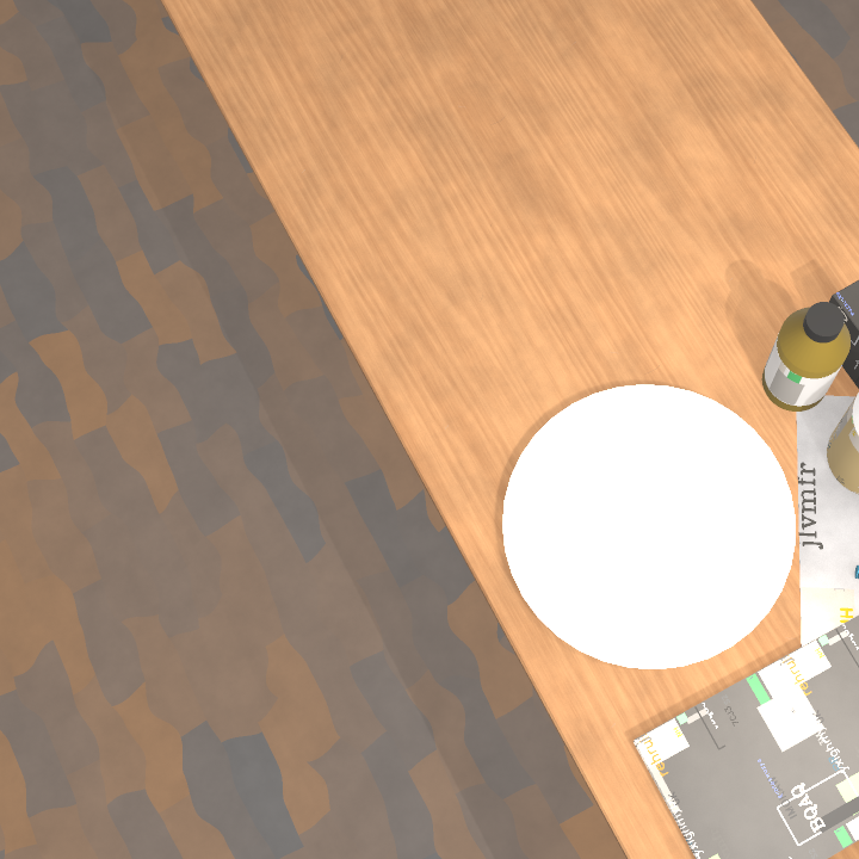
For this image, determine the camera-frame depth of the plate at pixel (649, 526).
Around 105.3 cm.
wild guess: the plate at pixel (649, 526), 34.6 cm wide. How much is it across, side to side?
I'd estimate 24.6 cm.
